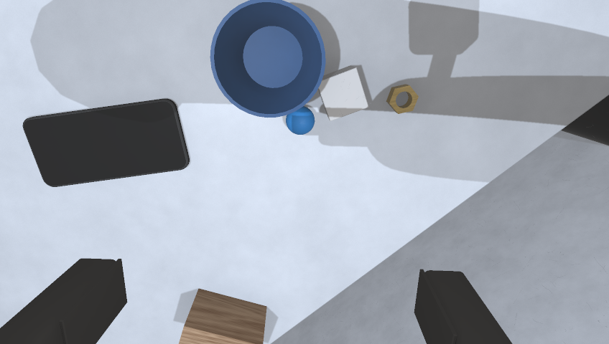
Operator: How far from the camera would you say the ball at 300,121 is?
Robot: In camera coordinates, the ball at 300,121 has a depth of 35.9 cm.
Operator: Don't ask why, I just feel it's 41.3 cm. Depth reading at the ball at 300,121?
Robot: Along the camera's viewing axis, the ball at 300,121 is 35.9 cm out.
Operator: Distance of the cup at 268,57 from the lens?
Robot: The distance between the lens and the cup at 268,57 is 36.4 cm.
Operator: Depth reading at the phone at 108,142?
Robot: The phone at 108,142 sits 38.2 cm from the camera.
